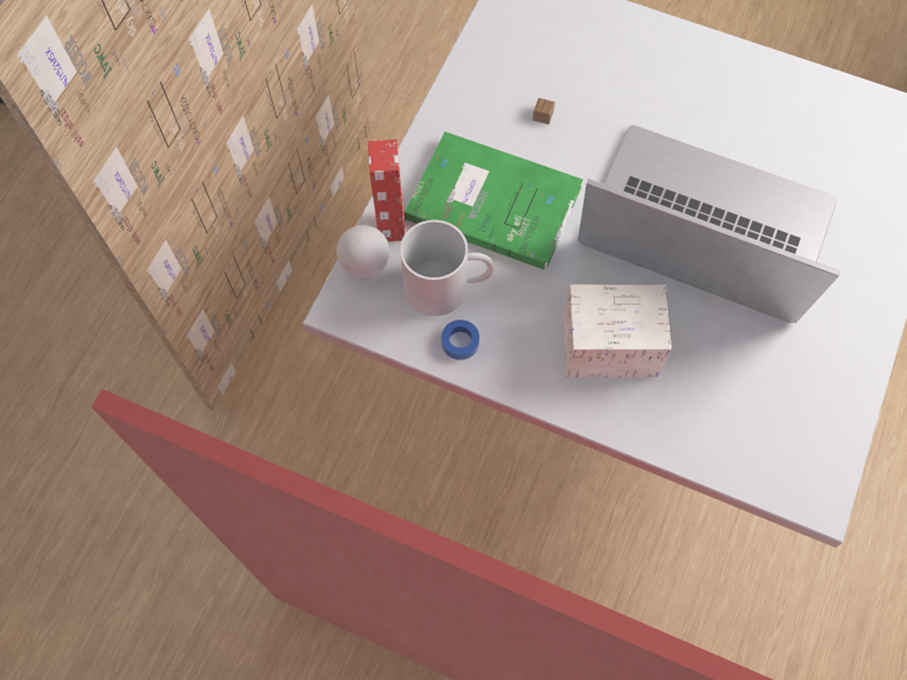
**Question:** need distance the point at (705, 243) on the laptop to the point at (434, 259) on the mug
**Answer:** 0.39 metres

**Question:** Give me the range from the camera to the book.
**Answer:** 1.5 metres

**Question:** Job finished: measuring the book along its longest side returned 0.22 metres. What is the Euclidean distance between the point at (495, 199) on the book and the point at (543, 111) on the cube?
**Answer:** 0.17 metres

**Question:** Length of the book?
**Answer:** 0.22 metres

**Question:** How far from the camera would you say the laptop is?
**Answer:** 1.3 metres

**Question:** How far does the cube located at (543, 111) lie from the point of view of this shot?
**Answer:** 1.54 metres

